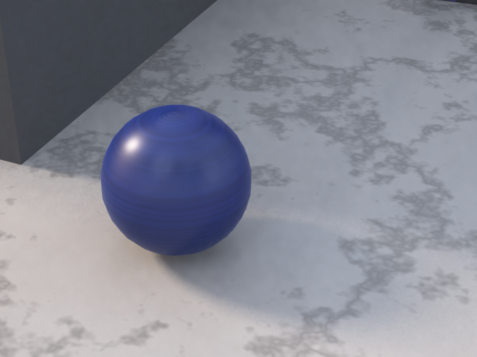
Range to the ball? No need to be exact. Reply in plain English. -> 23 cm, roughly.
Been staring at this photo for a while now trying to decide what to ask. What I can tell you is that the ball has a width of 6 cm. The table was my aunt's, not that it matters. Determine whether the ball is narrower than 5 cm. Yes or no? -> No
